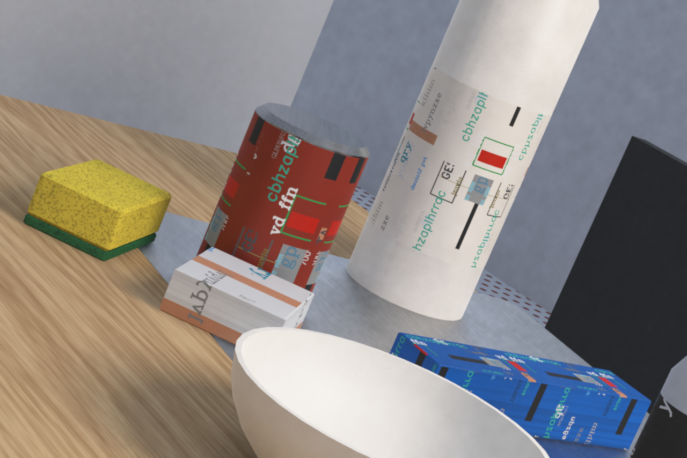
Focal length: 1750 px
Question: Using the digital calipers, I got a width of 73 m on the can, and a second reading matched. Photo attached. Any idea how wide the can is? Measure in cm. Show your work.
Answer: 73 m can't be right, so I'll go by the picture.
Distance ≈ 104.7 cm
Opposite edges: (228, 174), (342, 220)
Apparent span = √((342 - 228)² + (220 - 174)²) = 123 px
Physical span = distance × apparent span / focal length = 104.7 × 123 / 1750 = 7.4 cm
